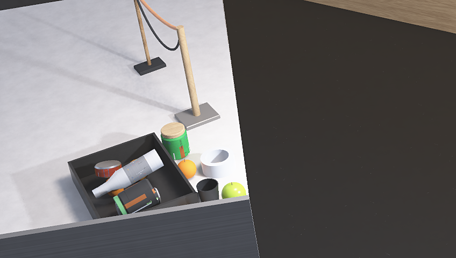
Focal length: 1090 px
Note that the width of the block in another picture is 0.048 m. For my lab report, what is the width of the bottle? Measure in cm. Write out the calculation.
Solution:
Distance from the camera ≈ 336.3 cm
Opposite edges: (122, 168), (131, 184)
Size in the image = sqrt((131 - 122)^2 + (184 - 168)^2) = 18 px
Actual size = distance from the camera * size in the image / focal length = 336.3 * 18 / 1090 = 5.6 cm
